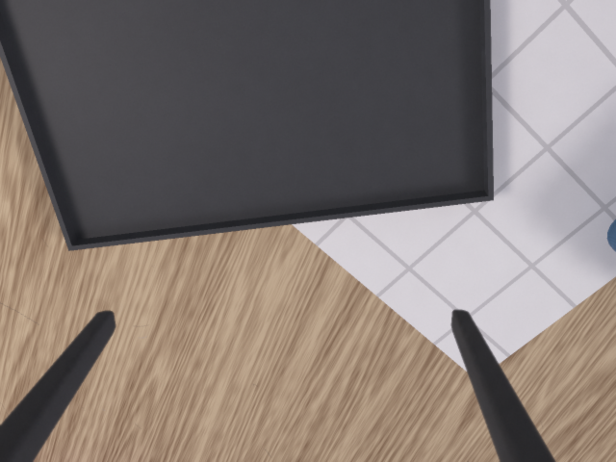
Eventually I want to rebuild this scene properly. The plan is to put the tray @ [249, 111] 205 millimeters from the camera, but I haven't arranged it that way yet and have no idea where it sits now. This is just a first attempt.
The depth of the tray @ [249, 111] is 286 millimeters.
